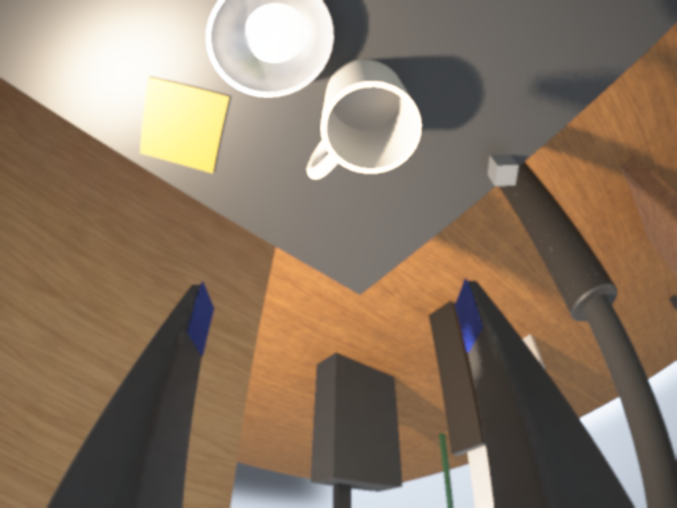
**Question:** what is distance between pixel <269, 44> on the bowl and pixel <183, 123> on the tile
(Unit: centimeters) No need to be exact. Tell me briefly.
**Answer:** ~11 cm

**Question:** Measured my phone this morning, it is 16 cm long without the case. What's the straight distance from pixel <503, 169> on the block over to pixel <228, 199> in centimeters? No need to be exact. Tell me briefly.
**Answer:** Around 28 cm, point to point.

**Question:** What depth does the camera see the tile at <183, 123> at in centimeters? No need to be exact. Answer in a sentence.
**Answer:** It's 30 cm away.

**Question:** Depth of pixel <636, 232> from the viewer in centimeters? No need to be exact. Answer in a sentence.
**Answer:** Pixel <636, 232> sits about 137 cm away.

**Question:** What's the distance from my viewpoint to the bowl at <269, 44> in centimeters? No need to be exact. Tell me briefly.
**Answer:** Depth: 25 cm.

